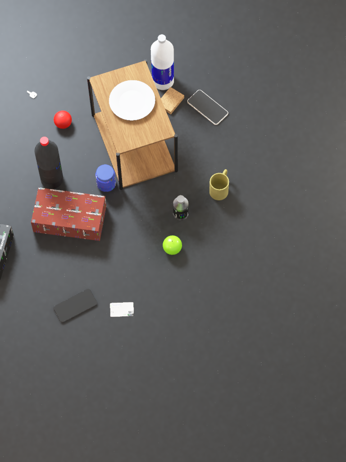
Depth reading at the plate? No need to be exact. 16ft
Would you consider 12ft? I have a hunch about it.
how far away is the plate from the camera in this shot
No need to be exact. 16ft
